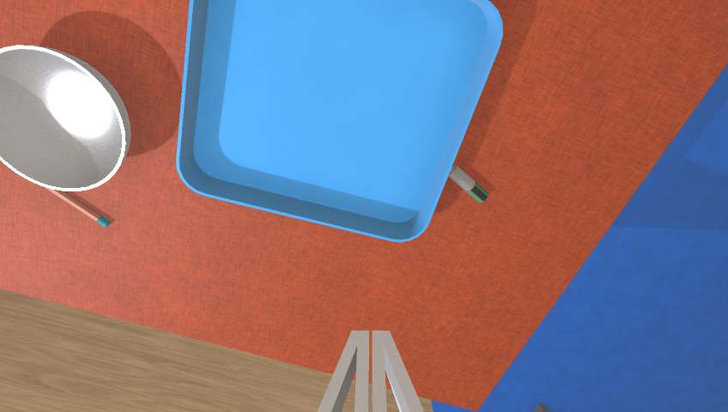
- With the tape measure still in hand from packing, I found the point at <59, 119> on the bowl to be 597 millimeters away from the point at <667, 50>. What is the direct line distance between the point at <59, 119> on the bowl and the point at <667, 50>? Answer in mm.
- 597 millimeters
